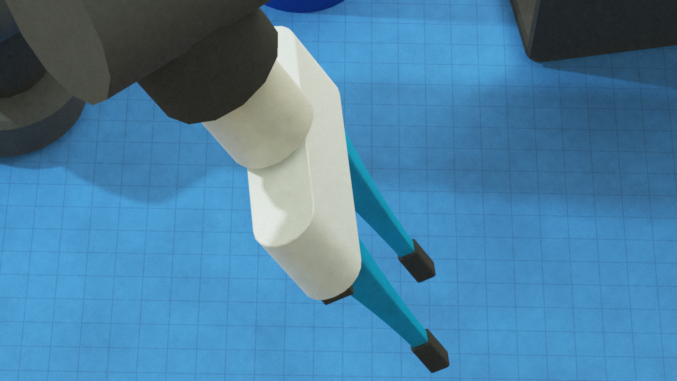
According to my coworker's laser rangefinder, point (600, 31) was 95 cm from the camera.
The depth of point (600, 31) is 95 cm.
